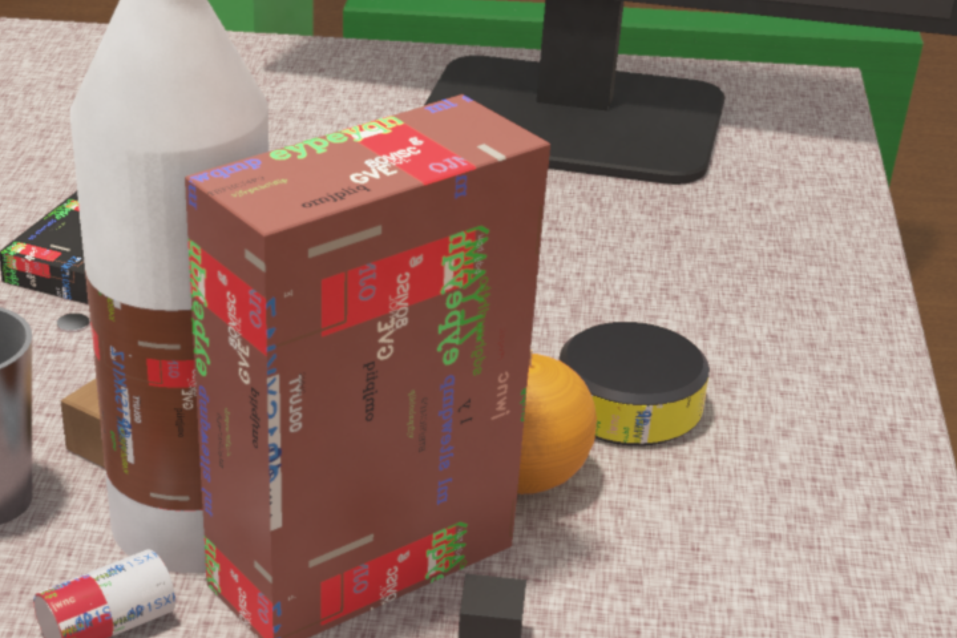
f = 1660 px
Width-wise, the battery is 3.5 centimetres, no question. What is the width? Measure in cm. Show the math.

Actual size = 3.5 cm (from the question)
So the width is 3.5 cm.
